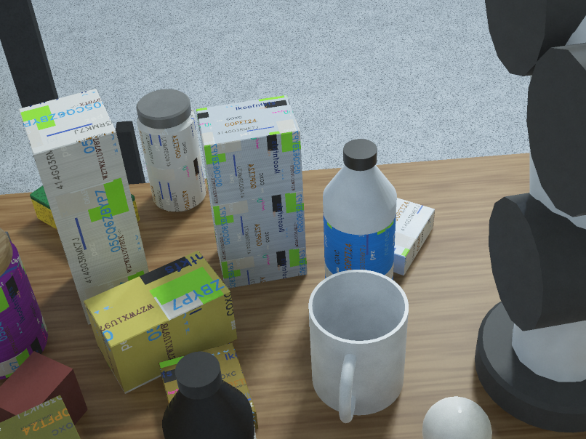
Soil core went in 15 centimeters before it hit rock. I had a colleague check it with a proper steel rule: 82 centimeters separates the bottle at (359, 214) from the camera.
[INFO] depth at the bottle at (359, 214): 82 centimeters.
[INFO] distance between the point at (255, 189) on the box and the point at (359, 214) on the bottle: 12 centimeters.
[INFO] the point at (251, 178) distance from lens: 85 centimeters.
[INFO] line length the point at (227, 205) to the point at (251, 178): 4 centimeters.
